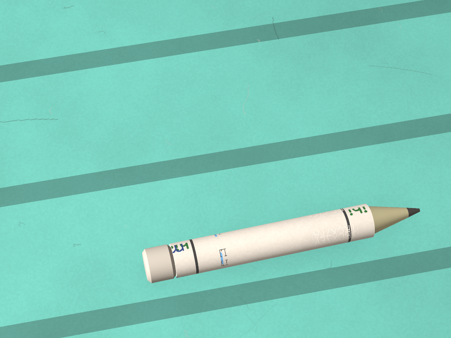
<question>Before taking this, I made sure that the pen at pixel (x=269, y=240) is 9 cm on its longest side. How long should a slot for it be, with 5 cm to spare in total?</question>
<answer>14 cm</answer>
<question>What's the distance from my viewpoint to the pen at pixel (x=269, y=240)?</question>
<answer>29 cm</answer>
